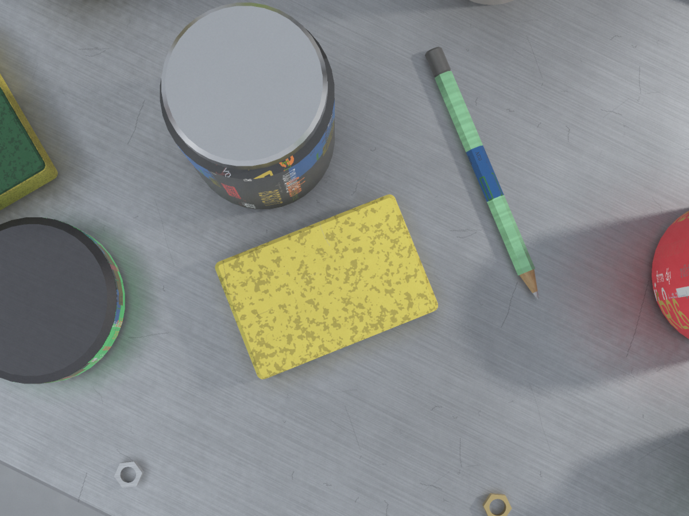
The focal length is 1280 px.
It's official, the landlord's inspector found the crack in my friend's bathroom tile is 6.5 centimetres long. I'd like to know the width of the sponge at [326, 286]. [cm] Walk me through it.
Depth ~ 65.5 cm
Edge pixels: (303, 228), (349, 344)
Size in pixels = sqrt((349 - 303)**2 + (344 - 228)**2) = 125 px
Actual size = depth * size in pixels / focal length = 65.5 * 125 / 1280 = 6.4 cm
